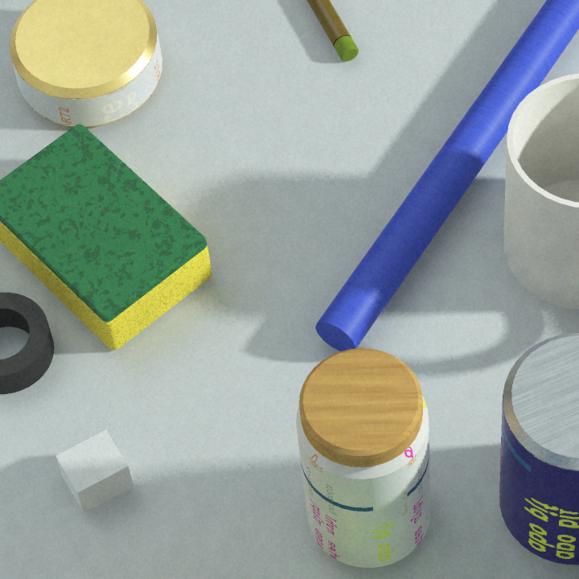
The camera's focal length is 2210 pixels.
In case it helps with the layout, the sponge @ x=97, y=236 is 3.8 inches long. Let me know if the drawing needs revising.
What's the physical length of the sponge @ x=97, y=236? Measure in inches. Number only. 3.8
